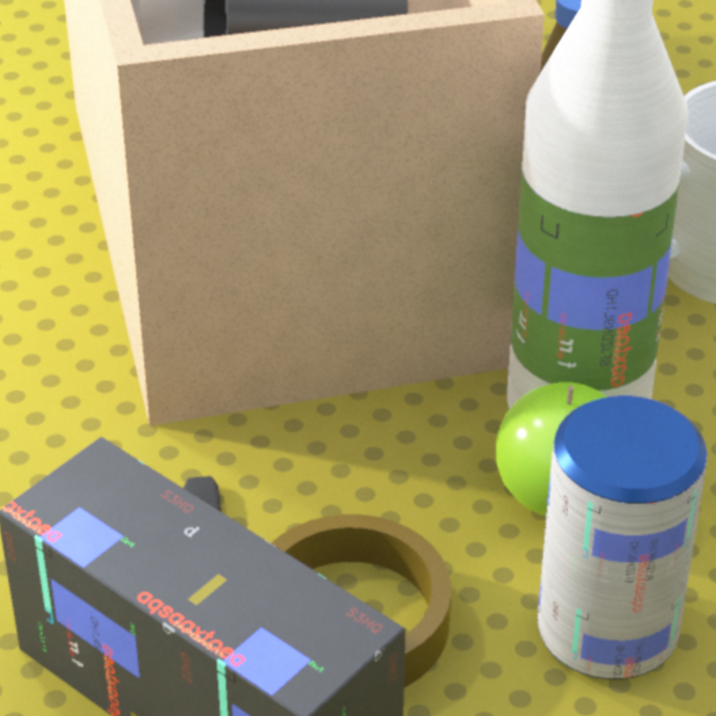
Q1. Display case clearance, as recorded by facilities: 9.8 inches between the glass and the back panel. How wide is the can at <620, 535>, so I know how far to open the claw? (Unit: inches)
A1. 2.5

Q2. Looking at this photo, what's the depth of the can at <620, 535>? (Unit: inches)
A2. 33.1

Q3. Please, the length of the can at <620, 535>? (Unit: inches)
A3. 5.2

